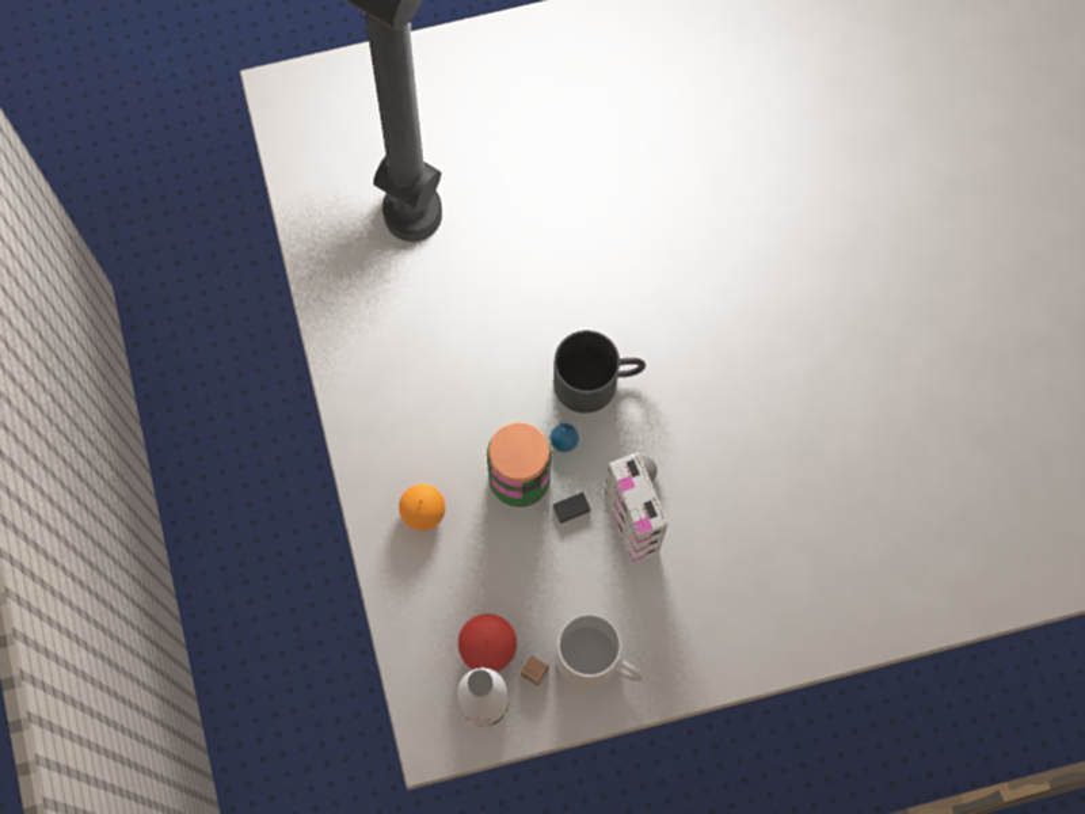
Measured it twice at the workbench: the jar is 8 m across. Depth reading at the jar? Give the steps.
8 m can't be right, so I'll go by the picture.
True span ≈ 7.9 cm
Edges: (487, 464), (549, 464)
Span in pixels = 549 − 487 = 62 px
Focal length ≈ 1850 px
Depth = focal length × true span ÷ span in pixels = 1850 × 7.9 ÷ 62 = 235.7 cm
